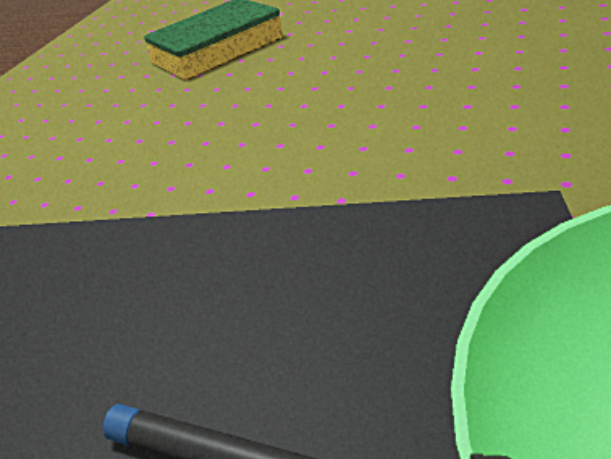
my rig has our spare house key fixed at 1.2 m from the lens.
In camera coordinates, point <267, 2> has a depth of 0.59 m.
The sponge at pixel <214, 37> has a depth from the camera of 0.46 m.
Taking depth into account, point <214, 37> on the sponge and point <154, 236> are 0.23 m apart.
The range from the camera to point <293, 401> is 0.21 m.
